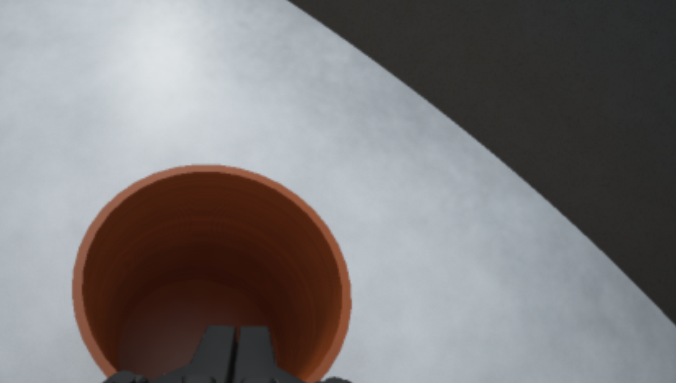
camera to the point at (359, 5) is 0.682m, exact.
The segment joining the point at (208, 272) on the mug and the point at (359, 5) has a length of 0.532m.
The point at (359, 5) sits 0.682m from the camera.
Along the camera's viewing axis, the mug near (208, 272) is 0.291m out.
